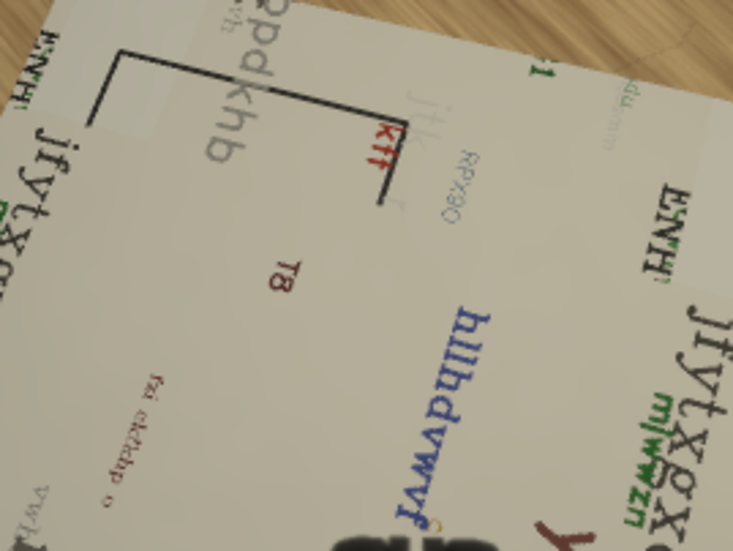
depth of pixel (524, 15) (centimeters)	25.4
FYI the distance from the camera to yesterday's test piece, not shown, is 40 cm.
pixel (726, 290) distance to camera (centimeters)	23
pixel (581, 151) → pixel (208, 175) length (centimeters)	8.8
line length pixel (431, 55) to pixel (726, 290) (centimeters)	8.7
